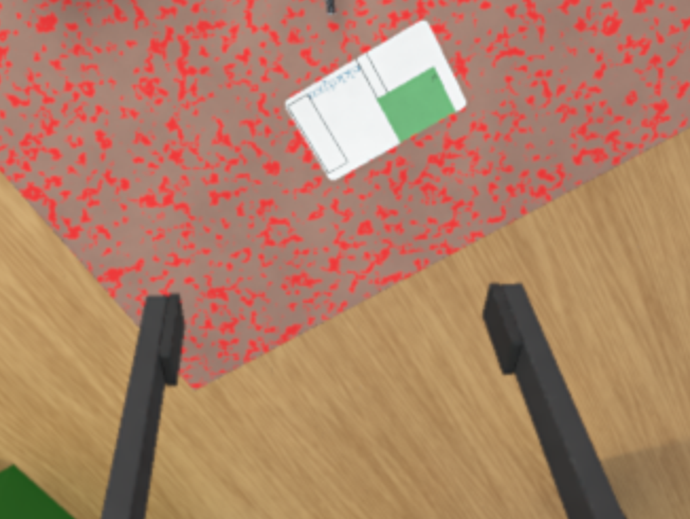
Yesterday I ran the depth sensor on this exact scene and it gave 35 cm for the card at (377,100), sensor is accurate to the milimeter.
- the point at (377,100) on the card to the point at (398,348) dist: 106 cm
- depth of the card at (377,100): 35 cm
